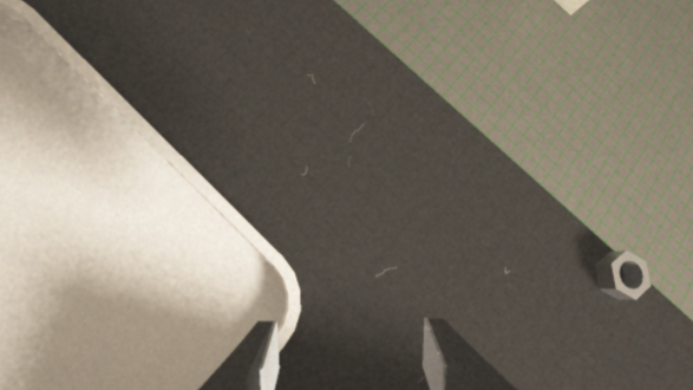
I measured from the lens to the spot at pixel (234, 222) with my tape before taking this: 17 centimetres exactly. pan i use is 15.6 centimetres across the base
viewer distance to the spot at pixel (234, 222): 17 centimetres
